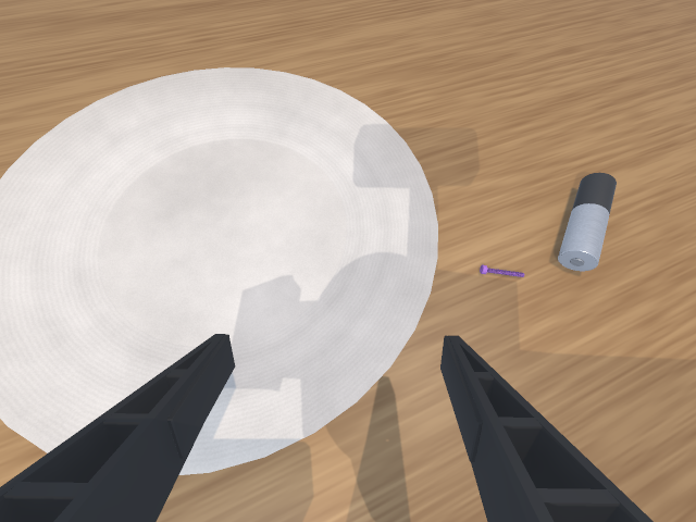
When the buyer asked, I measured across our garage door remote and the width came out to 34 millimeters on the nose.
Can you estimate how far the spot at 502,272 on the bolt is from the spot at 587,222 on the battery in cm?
6.2

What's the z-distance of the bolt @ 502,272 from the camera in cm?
19

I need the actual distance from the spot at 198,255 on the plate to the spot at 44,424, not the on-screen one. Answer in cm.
9.8

